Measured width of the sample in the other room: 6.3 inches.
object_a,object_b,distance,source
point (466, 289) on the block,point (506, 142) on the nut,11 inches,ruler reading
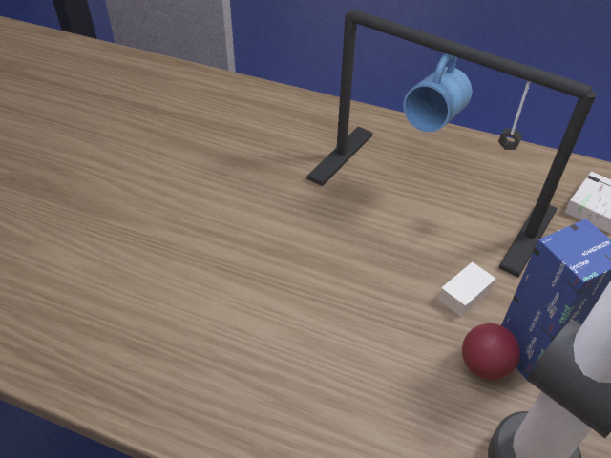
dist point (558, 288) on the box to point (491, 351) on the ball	6 inches.
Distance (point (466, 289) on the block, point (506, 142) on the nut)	11 inches.
